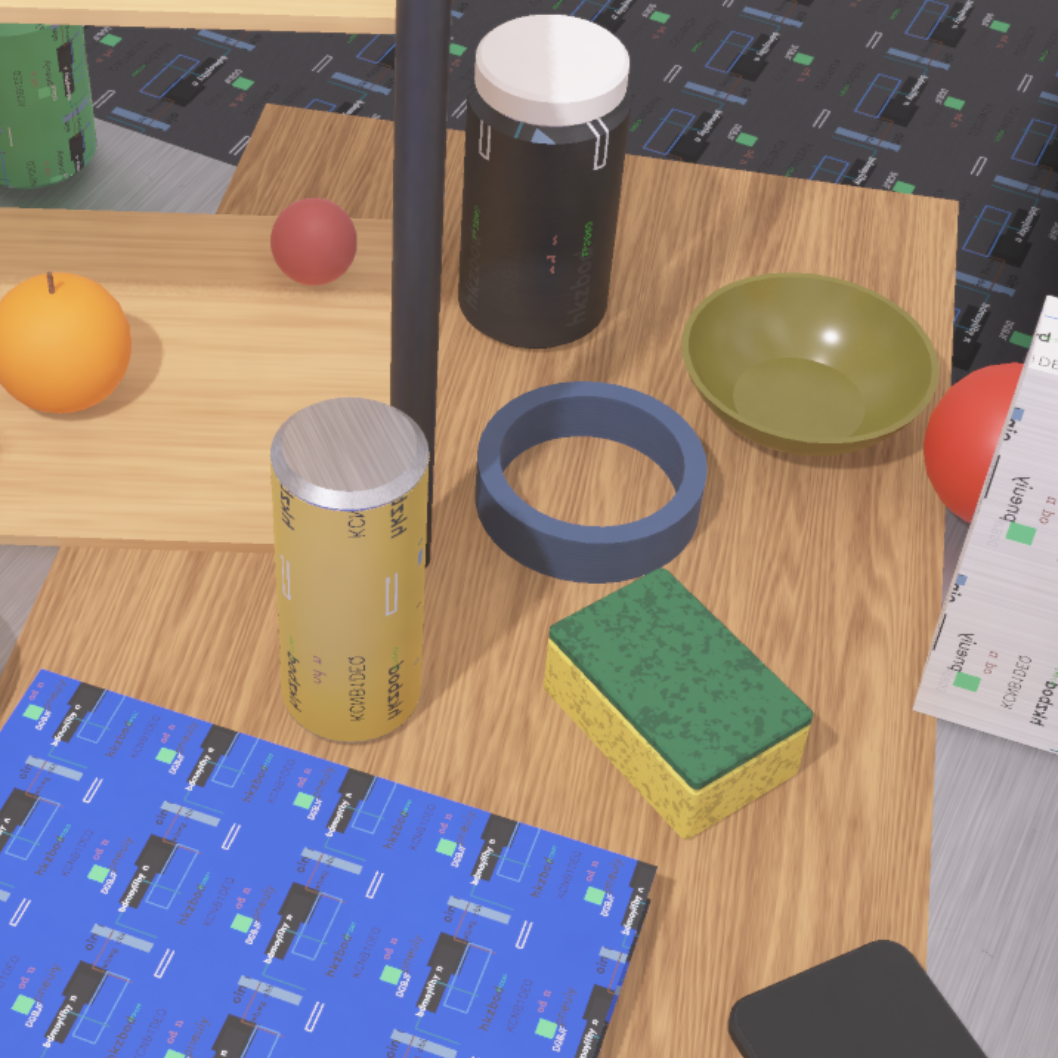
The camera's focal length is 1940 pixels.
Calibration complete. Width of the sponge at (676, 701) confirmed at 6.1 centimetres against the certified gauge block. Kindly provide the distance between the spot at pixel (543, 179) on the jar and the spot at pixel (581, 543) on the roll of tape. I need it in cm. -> 14.7
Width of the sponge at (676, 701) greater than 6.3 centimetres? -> No
